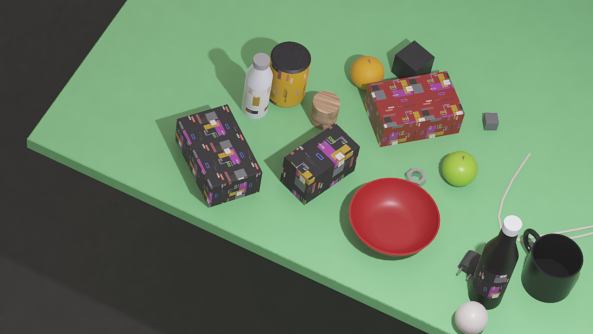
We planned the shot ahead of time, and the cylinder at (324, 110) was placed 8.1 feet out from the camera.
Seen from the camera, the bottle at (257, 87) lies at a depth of 8 feet.
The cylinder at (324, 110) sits 8.1 feet from the camera.
